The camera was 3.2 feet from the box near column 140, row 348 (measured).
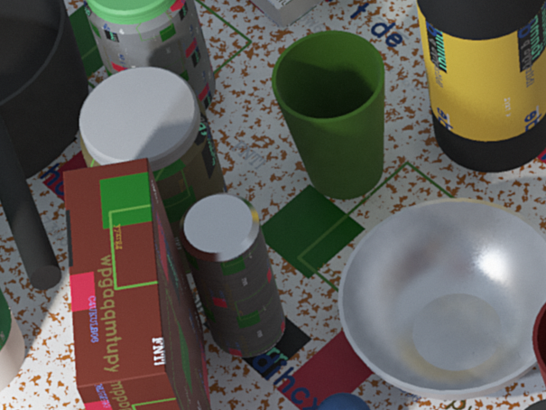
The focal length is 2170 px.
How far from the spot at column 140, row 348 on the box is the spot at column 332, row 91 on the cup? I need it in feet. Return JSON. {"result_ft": 0.9}
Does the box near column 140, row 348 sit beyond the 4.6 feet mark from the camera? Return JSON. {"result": false}
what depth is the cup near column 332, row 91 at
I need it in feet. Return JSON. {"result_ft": 3.9}
